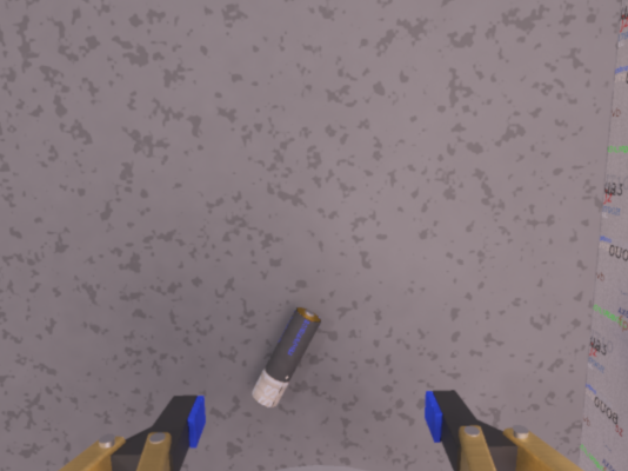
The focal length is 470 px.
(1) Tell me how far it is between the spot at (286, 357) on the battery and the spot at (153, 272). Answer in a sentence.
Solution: The 3D distance between the spot at (286, 357) on the battery and the spot at (153, 272) comes to 3.1 inches.
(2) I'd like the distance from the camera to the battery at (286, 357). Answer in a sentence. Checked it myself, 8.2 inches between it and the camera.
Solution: The battery at (286, 357) is at a depth of 8.2 inches.
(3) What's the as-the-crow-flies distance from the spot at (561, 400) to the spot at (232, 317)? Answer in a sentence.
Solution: The segment joining the spot at (561, 400) and the spot at (232, 317) has a length of 6.5 inches.
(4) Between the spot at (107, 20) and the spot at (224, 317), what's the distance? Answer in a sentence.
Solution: Between the spot at (107, 20) and the spot at (224, 317), the distance is 5.4 inches.
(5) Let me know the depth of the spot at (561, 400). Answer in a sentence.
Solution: The distance from the camera to the spot at (561, 400) is 8.9 inches.
